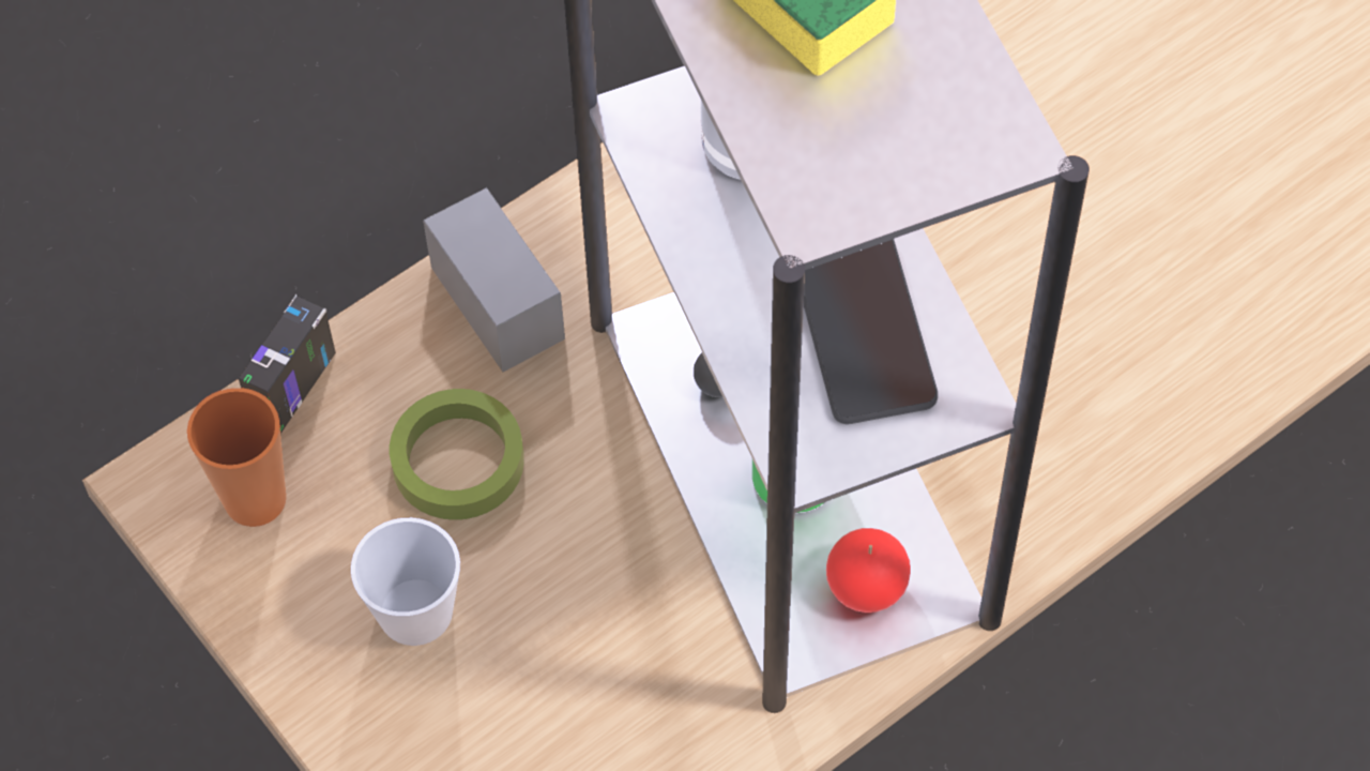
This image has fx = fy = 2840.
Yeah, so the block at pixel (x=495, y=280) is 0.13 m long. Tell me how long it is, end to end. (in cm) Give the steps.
True size ≈ 13.0 cm (given)
Answer: 13.0 cm
